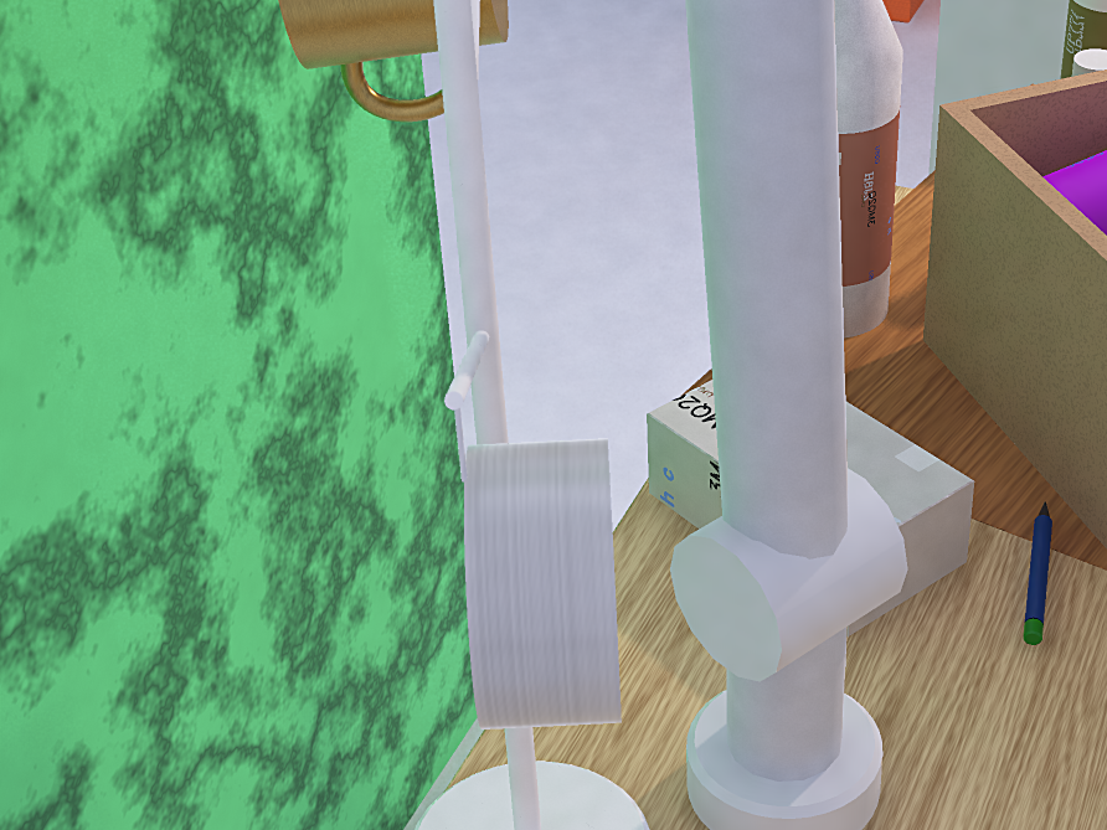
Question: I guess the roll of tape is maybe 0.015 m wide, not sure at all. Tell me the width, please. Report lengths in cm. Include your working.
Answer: Depth: about 64.5 cm
Edges: (465, 587), (614, 580)
Span in the image = sqrt((614 - 465)^2 + (587 - 580)^2) = 149 px
Focal length: about 2000 px
Actual span = depth * span in the image / focal length = 64.5 * 149 / 2000 = 4.8 cm
